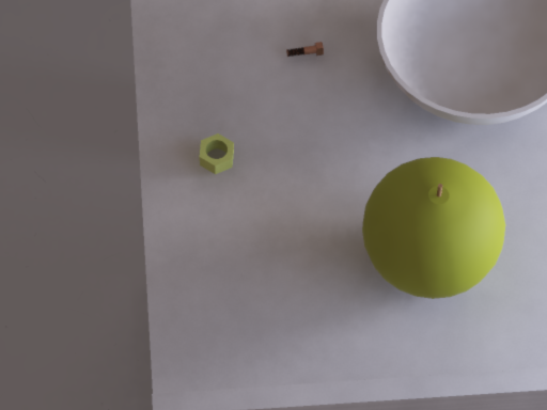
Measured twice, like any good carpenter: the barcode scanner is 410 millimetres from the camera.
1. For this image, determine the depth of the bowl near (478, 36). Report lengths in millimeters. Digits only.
1275
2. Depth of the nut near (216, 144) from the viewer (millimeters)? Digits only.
1234
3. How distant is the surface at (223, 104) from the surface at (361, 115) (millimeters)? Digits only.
82
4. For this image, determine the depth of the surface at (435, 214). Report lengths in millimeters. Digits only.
1136
